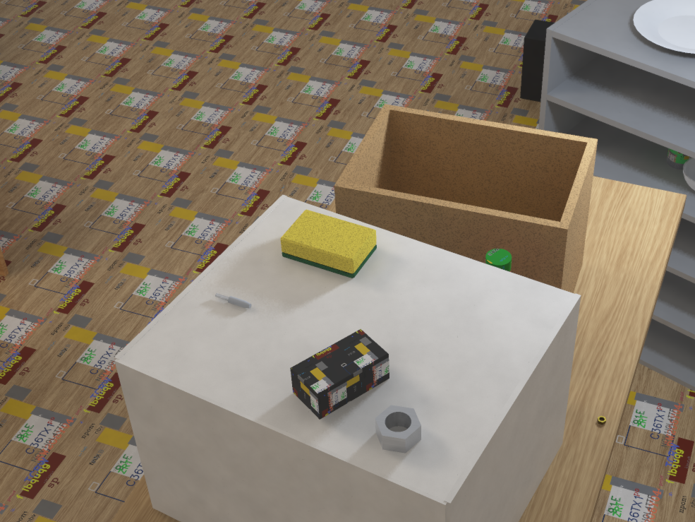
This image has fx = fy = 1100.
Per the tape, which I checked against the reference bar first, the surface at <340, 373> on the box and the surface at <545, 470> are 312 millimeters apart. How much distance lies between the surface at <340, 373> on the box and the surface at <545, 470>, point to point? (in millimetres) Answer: 312 millimeters
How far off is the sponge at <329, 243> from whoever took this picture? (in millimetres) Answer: 1040 millimeters
